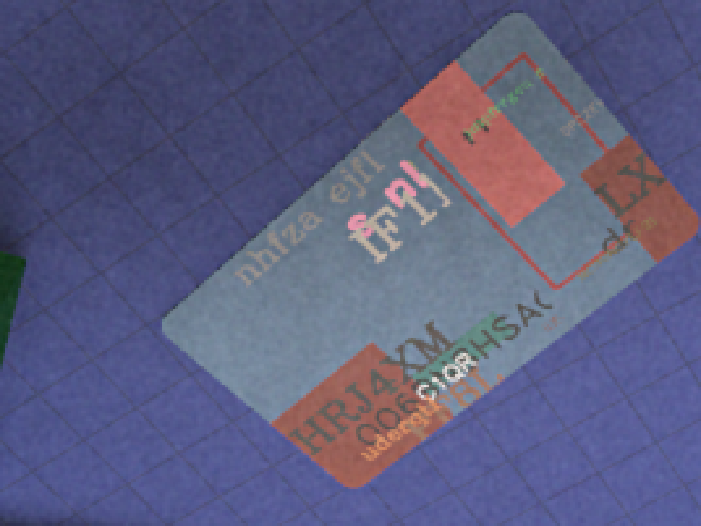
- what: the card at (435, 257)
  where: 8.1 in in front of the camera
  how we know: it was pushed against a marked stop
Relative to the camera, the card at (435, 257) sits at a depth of 8.1 in.
